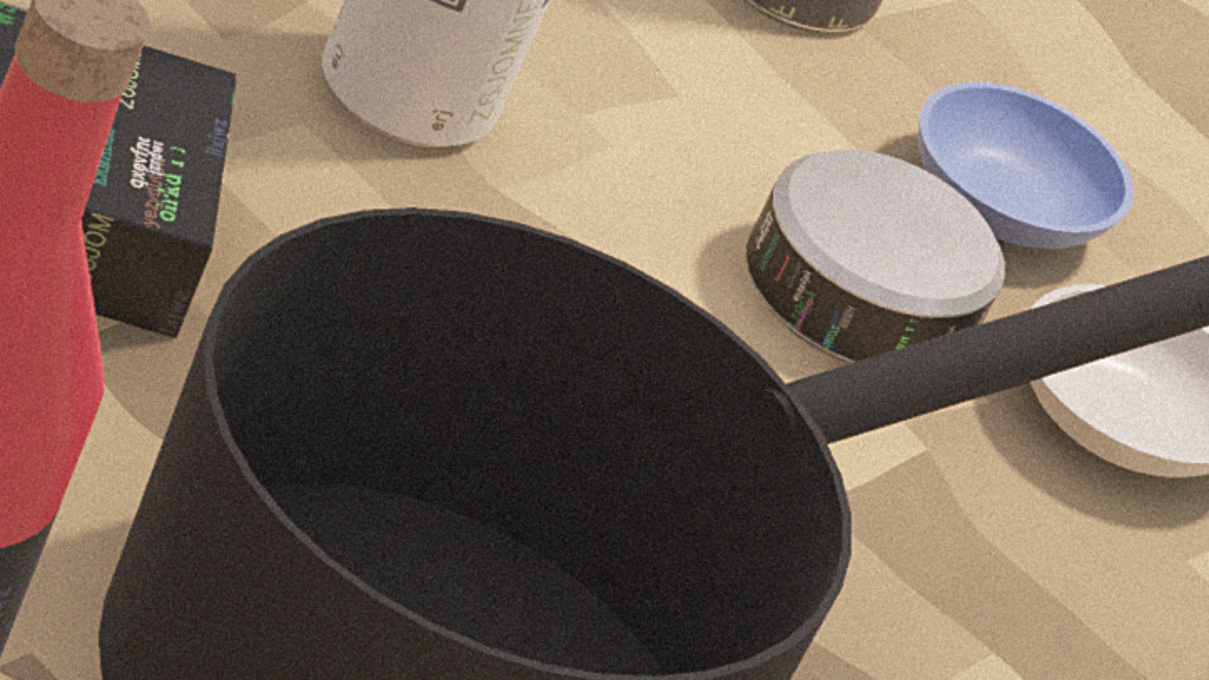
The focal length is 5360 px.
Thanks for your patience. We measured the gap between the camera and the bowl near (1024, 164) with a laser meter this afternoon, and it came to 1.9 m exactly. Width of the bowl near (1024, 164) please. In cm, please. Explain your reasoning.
Distance from the camera ≈ 190.0 cm (your figure)
Endpoints: (946, 89), (1098, 234)
Size in pixels = √((1098 − 946)² + (234 − 89)²) = 210 px
True size = distance from the camera × size in pixels / focal length = 190.0 × 210 / 5360 = 7.4 cm
